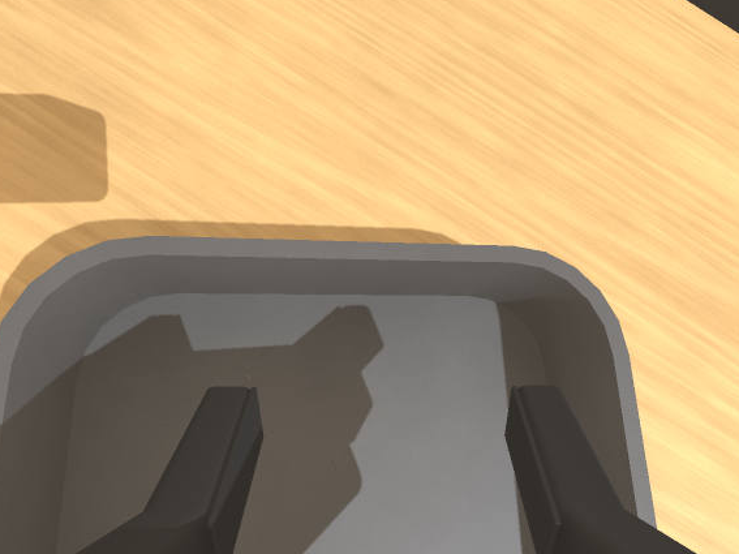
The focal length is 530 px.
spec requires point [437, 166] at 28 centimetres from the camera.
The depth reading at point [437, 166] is 19.6 centimetres.
